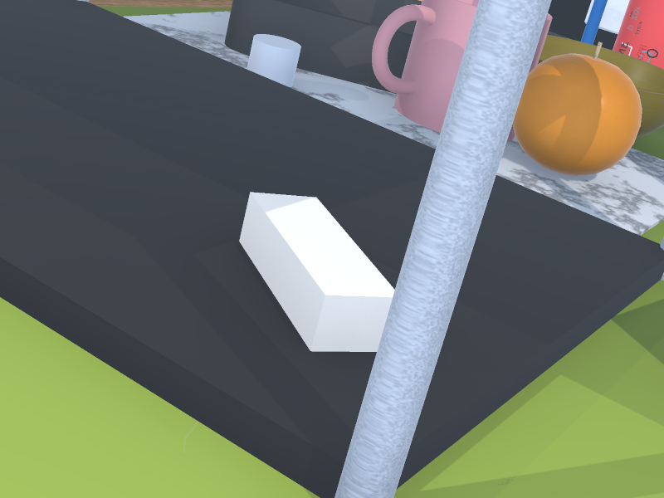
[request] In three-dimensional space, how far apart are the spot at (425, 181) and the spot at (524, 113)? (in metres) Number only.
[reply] 0.126
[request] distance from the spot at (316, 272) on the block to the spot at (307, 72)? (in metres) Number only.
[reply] 0.409
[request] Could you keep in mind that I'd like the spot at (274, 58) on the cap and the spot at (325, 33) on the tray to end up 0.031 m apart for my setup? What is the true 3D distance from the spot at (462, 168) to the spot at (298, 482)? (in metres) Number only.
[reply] 0.115
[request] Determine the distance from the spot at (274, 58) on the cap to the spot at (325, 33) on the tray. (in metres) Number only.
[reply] 0.072
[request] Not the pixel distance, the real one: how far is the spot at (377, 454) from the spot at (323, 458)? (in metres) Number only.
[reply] 0.026
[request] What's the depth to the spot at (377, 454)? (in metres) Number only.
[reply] 0.289
